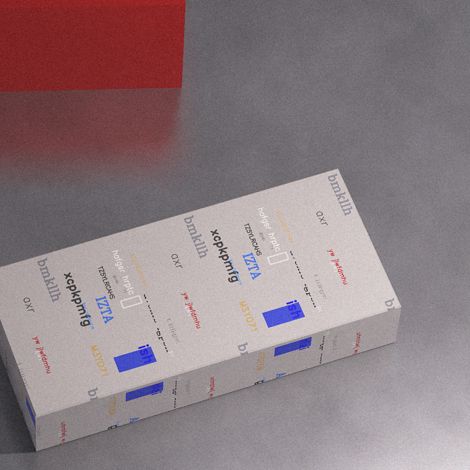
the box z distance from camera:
4.7ft
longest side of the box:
0.6ft
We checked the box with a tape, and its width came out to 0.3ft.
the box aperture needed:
0.3ft
